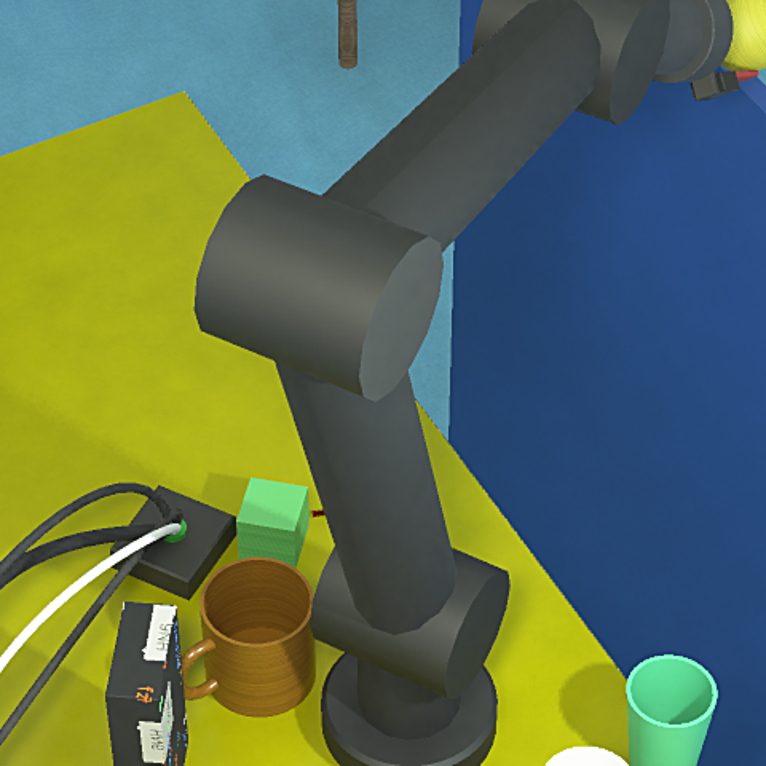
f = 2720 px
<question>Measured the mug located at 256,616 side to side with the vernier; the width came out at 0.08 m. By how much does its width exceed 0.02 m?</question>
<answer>0.06 m</answer>
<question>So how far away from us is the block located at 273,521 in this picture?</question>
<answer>2.12 m</answer>
